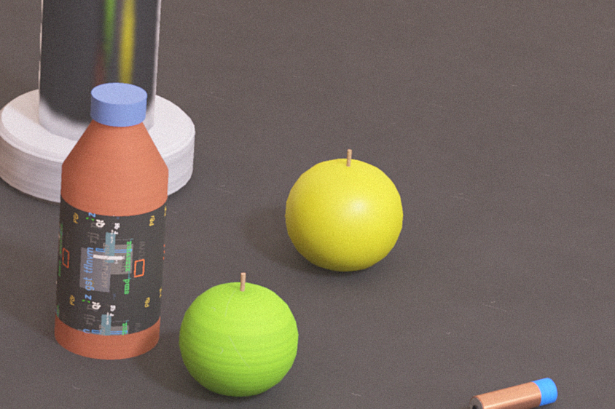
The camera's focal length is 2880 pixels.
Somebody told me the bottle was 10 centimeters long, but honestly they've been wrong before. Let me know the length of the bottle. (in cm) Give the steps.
Depth: about 158.6 cm
Edges: (106, 359), (119, 83)
Size in the image = sqrt((119 - 106)^2 + (359 - 83)^2) = 276 px
True size = depth * size in the image / focal length = 158.6 * 276 / 2880 = 15.2 cm
